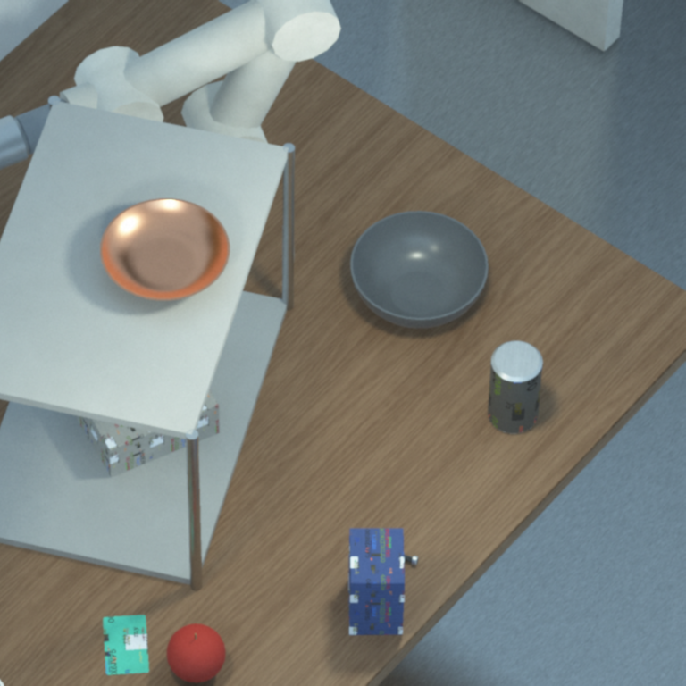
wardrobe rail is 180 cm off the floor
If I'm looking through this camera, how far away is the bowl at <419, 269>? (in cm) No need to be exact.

553

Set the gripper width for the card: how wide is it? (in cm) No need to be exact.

5

